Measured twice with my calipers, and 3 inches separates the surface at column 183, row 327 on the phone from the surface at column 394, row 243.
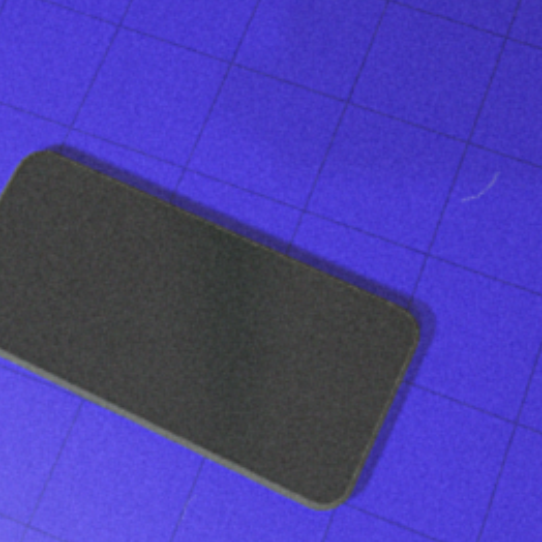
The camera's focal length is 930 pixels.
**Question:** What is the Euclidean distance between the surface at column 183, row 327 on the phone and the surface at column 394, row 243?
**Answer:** 3 inches

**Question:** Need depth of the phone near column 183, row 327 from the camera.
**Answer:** 11.6 inches

